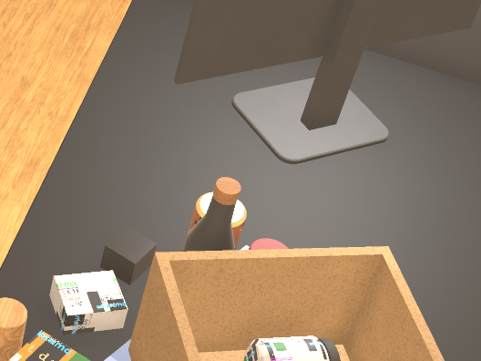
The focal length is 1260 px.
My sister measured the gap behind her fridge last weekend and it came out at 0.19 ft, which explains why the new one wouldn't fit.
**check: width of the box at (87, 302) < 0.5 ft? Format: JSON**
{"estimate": true}

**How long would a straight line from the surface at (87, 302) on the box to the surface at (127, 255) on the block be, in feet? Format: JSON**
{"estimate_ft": 0.3}

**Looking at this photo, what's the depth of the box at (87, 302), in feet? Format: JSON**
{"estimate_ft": 5.1}

